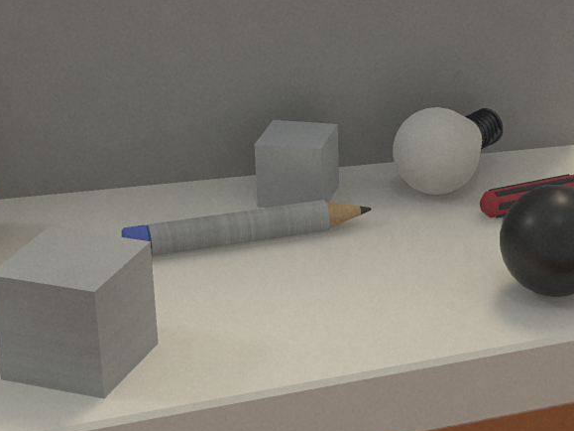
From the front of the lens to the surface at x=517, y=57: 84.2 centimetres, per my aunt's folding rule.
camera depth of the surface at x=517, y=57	84.2 centimetres.
